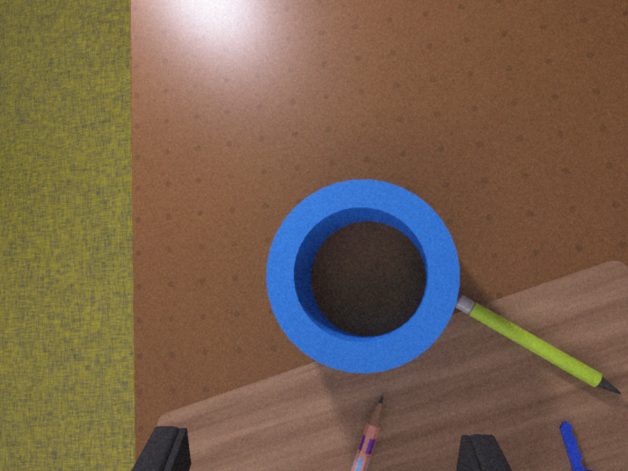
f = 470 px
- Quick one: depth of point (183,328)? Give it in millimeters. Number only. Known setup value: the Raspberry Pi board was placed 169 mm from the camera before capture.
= 334
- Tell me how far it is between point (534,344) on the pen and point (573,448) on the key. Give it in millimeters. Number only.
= 62
